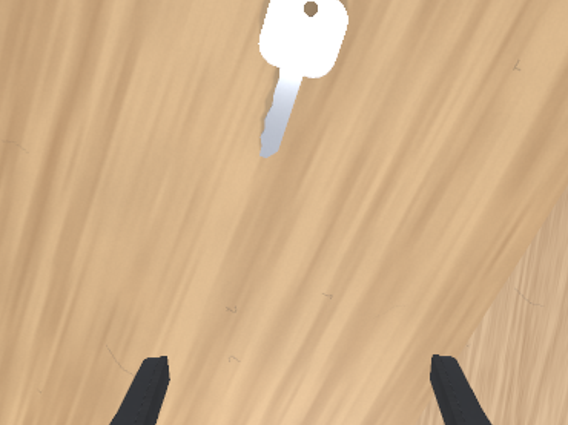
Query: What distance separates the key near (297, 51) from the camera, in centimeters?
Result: 14.2 centimetres
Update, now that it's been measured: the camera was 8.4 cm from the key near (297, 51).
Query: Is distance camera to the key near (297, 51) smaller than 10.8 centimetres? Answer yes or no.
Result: yes
